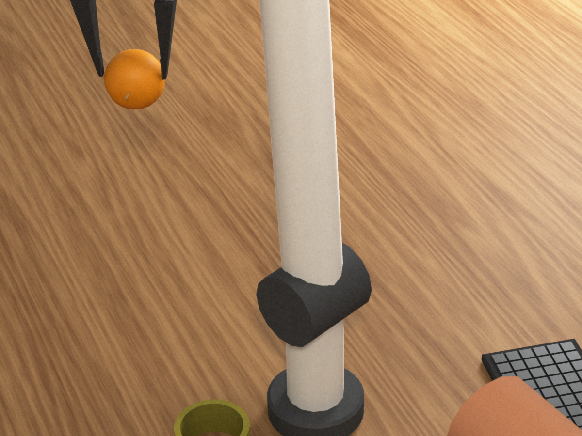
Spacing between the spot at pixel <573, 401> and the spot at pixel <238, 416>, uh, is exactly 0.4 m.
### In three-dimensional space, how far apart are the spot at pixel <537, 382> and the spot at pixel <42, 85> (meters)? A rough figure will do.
Straight line: 1.1 m.

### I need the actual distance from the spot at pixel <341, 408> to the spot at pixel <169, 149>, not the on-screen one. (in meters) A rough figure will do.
It comes to 0.7 m.

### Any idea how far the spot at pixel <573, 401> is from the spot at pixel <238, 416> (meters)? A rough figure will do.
It's 0.4 m, as stated.

